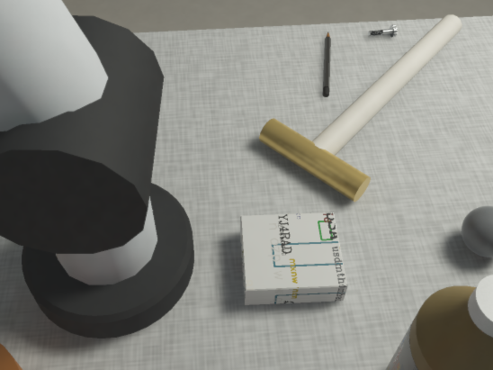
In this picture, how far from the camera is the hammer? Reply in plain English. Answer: It's about 560 mm away.
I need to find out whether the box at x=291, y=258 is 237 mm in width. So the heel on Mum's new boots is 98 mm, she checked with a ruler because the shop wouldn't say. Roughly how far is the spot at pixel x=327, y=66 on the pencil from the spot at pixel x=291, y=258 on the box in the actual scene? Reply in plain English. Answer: That's roughly 261 mm.
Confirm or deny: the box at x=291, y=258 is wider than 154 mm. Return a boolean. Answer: False
